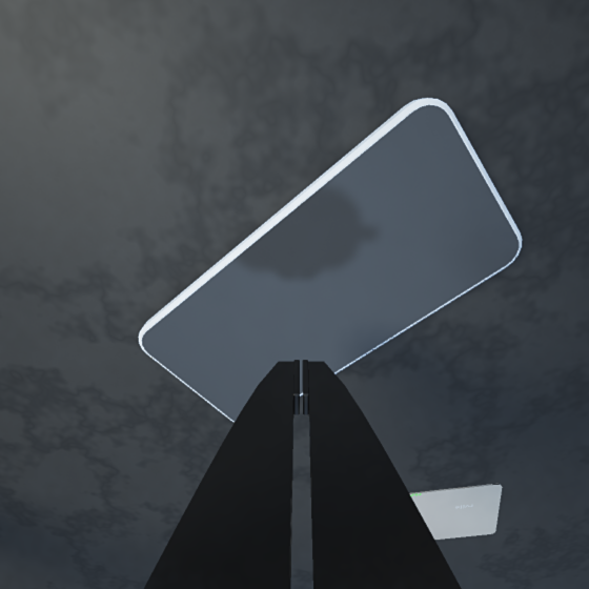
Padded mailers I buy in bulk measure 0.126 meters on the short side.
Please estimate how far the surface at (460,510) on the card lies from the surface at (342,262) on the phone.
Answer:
approx. 0.199 meters
